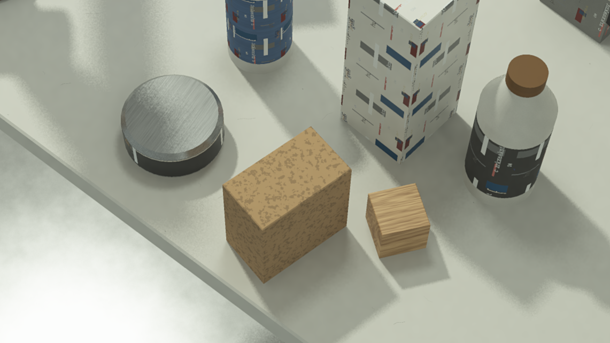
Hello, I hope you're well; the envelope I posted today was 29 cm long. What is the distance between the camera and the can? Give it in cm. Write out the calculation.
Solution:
Physical size ≈ 8.4 cm
Edge pixels: (121, 129), (223, 122)
Size in pixels = sqrt((223 - 121)^2 + (129 - 122)^2) = 102 px
Focal length ≈ 1320 px
Depth = focal length * physical size / size in pixels = 1320 * 8.4 / 102 = 108.7 cm
